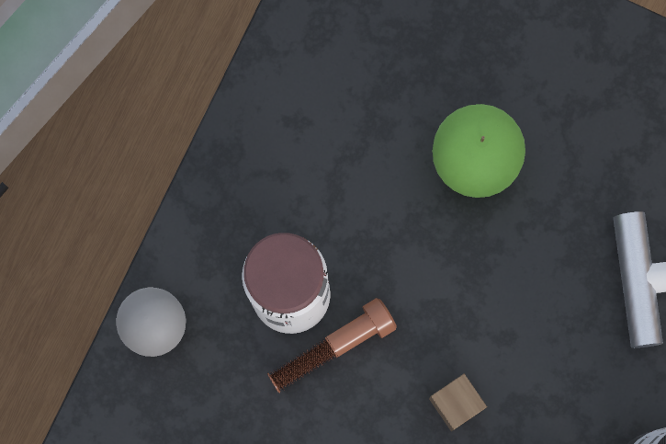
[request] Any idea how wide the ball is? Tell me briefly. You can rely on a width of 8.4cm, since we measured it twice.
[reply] The stated value is 8.4cm.
